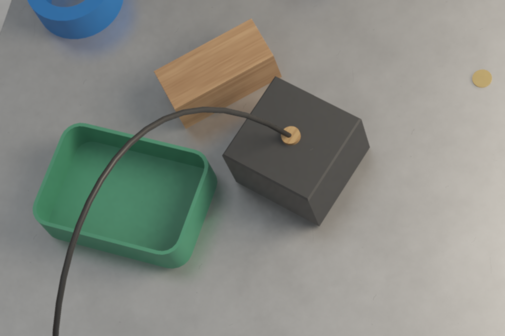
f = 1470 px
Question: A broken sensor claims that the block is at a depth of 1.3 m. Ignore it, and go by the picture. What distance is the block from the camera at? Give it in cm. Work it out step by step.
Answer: Actual span ≈ 13.2 cm
Edges: (169, 100), (267, 46)
Apparent span = sqrt((267 - 169)^2 + (100 - 46)^2) = 112 px
Distance from the camera = focal length * actual span / apparent span = 1470 * 13.2 / 112 = 173.2 cm
